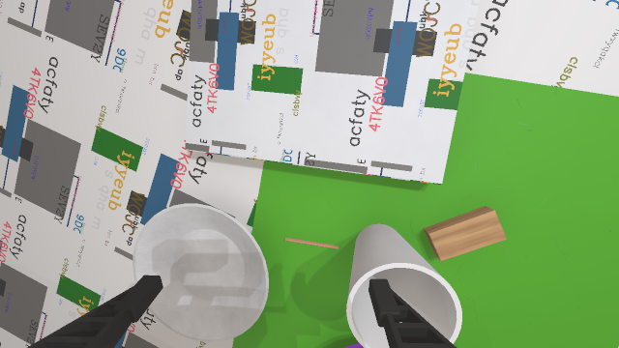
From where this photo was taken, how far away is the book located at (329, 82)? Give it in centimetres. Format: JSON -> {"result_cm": 19.6}
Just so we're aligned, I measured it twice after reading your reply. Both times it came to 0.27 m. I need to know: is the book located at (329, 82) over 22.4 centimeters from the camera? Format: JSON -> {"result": true}
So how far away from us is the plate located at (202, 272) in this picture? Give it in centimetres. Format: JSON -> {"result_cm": 35.7}
